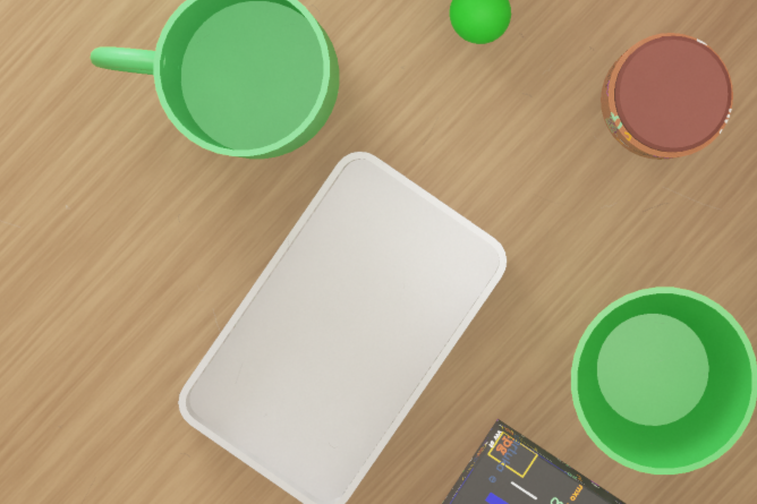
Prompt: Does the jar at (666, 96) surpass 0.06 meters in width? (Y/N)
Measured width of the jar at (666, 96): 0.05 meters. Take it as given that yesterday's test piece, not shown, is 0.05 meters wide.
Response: N

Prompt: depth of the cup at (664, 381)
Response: That's 1.1 meters.

